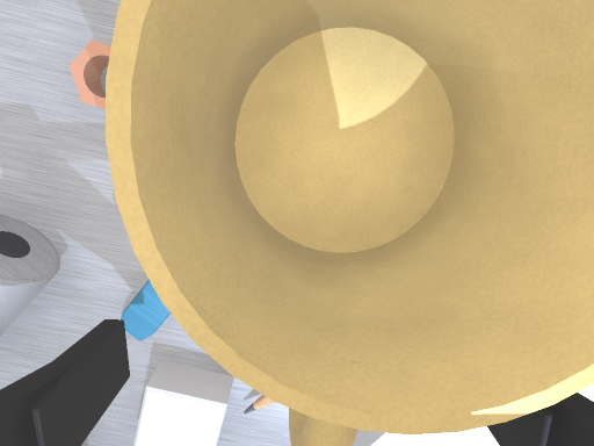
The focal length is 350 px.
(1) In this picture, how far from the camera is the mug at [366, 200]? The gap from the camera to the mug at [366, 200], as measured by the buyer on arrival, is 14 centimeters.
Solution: Using the given value, 14 centimeters.
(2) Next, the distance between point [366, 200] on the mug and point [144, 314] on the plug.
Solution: 10 centimeters
